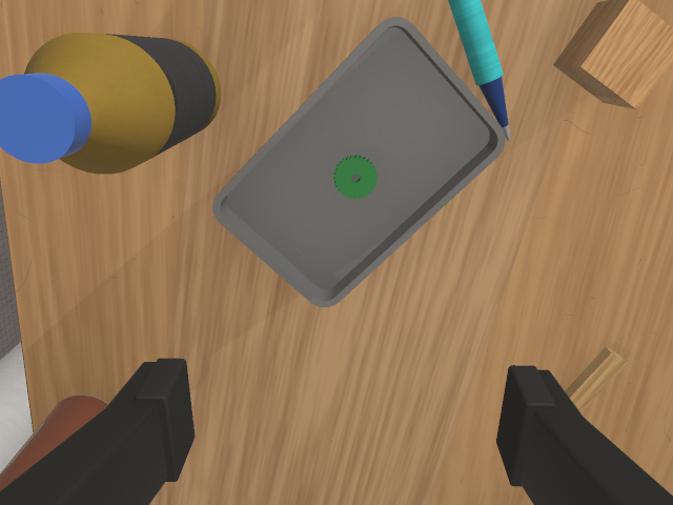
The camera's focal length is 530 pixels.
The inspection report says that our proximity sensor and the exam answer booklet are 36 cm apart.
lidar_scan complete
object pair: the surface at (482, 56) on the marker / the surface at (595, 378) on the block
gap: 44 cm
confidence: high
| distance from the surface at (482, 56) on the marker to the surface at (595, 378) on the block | 44 cm. |
